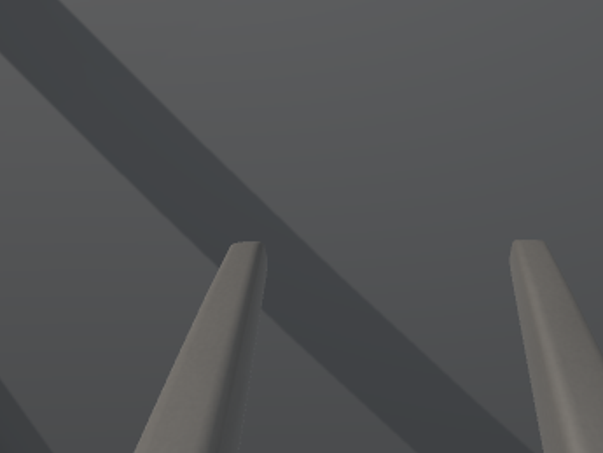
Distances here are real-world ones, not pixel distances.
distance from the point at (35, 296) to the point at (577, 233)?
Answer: roughly 20 inches
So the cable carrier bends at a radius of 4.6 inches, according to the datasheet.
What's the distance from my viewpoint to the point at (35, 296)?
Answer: roughly 25.2 inches
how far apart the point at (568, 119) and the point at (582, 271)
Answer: roughly 5.1 inches
